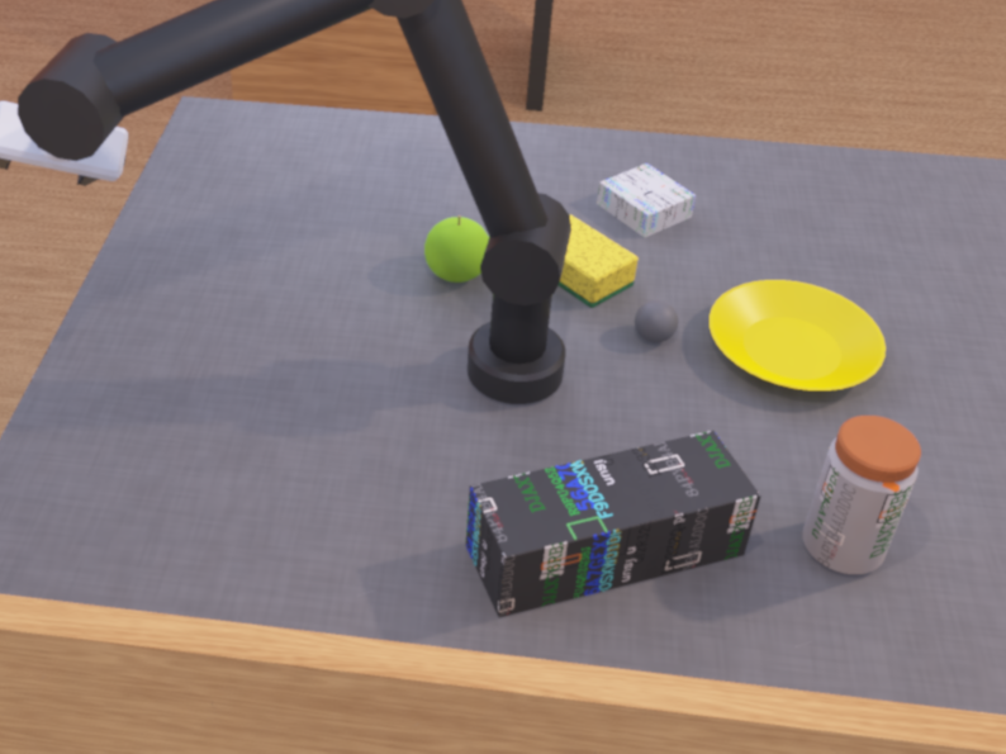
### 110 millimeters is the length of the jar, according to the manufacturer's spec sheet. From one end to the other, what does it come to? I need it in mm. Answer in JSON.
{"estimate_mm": 110}

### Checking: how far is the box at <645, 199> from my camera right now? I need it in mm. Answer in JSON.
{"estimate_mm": 1148}

